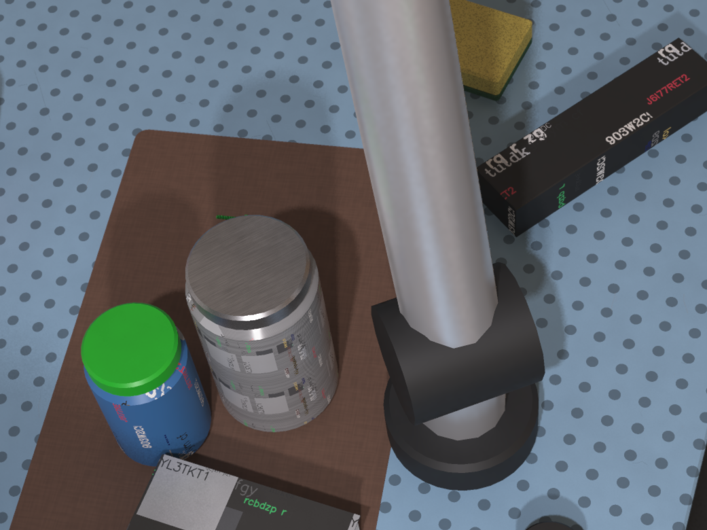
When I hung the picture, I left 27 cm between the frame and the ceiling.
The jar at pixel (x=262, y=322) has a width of 8 cm.
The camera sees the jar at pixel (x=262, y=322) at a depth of 91 cm.
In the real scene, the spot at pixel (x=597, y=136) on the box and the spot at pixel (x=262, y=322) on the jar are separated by 32 cm, point to point.
